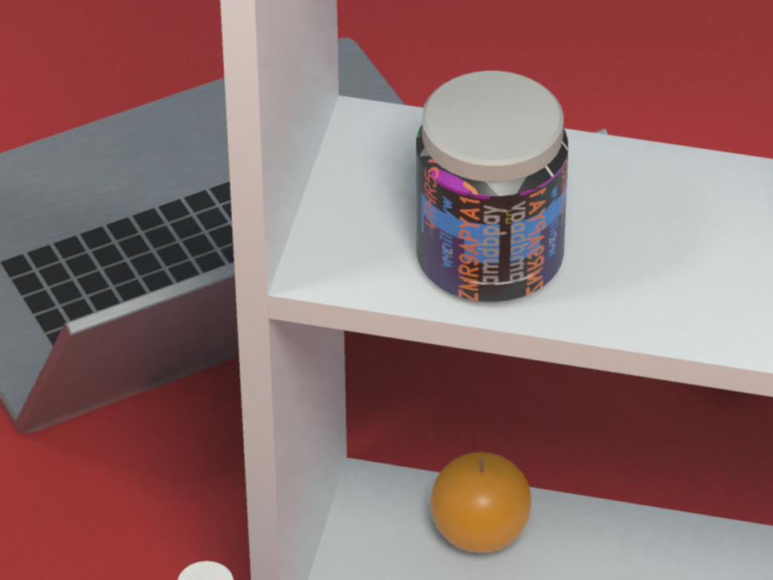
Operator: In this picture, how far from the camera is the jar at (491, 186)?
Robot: 1.73 m
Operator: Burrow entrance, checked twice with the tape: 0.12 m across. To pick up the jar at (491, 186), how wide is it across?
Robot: 0.08 m
